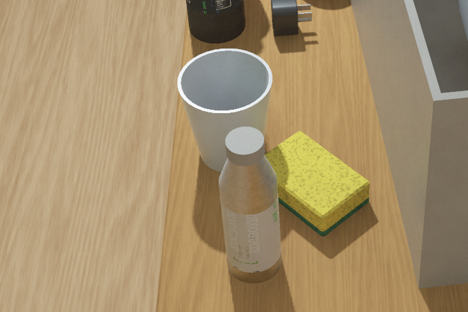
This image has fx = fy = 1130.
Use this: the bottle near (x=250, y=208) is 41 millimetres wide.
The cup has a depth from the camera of 967 millimetres.
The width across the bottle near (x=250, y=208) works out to 41 millimetres.
